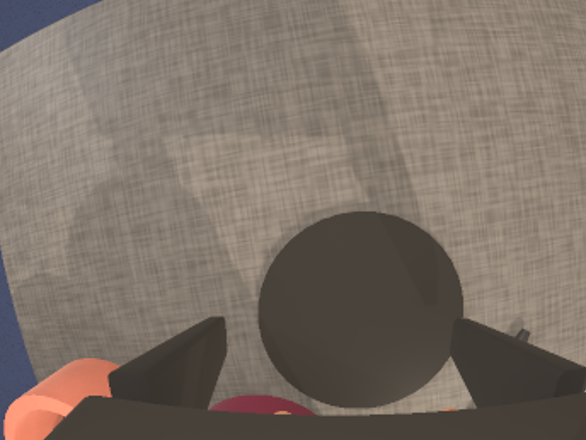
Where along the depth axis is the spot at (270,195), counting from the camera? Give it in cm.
17.4 centimeters

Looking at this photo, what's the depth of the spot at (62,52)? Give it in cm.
17.9 centimeters

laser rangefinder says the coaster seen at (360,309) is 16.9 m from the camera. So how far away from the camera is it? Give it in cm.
I think there's been a mix-up: it looks like 16.9 centimeters, not 16.9 m.

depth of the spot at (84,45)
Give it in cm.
17.8 centimeters

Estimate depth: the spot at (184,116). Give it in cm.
17.5 centimeters

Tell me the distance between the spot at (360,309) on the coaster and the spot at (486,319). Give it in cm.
6.4 centimeters

